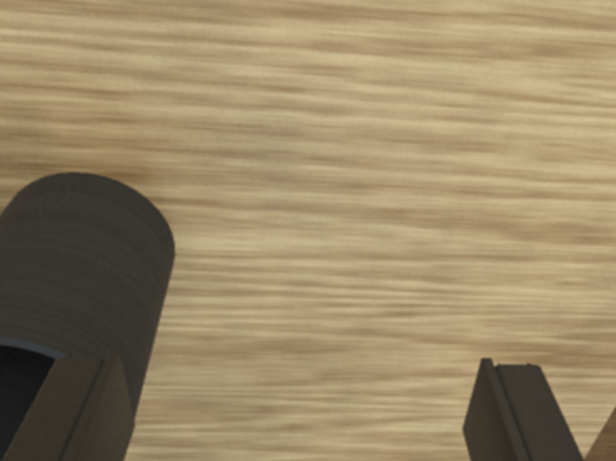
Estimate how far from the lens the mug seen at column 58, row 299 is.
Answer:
roughly 15.2 cm
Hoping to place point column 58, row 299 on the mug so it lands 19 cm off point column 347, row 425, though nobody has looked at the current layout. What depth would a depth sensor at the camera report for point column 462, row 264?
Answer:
roughly 23.9 cm
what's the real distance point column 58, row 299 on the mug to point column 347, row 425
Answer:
roughly 19.2 cm
